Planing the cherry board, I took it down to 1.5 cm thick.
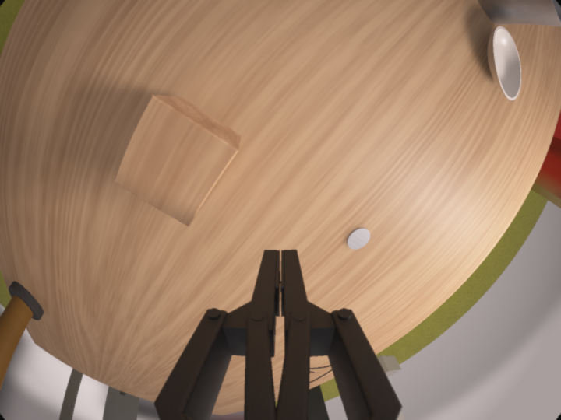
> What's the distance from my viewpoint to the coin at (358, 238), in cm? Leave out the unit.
19.2
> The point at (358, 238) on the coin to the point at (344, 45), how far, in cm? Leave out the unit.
16.3
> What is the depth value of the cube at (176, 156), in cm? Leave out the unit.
8.9
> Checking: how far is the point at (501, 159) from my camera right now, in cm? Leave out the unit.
18.3
